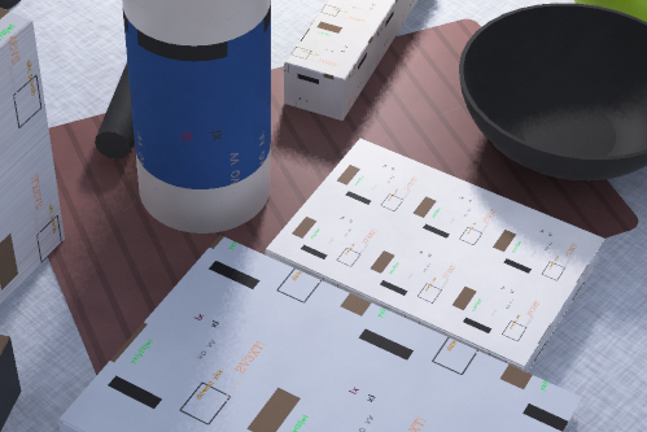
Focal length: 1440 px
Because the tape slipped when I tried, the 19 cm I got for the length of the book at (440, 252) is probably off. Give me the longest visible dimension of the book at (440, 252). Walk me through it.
Depth ≈ 90.4 cm
Opposite edges: (314, 192), (568, 306)
Apparent size = √((568 - 314)² + (306 - 192)²) = 278 px
Physical size = depth · apparent size / focal length = 90.4 · 278 / 1440 = 17.5 cm
